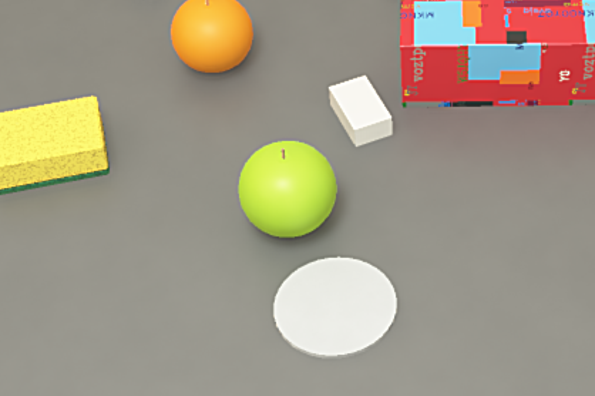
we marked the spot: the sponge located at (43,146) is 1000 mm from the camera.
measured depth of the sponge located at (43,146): 1000 mm
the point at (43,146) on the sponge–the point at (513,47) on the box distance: 331 mm
